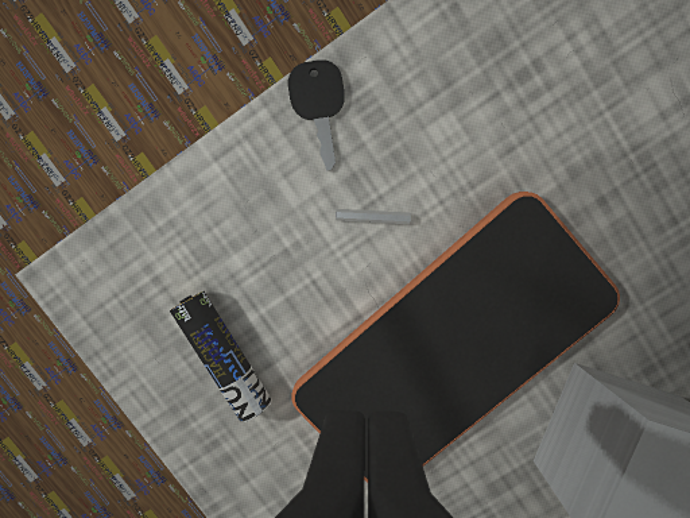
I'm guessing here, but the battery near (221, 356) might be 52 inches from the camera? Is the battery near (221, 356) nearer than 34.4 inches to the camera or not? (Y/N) Y.
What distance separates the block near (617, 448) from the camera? 6.9 inches.
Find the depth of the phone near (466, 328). 8.4 inches.
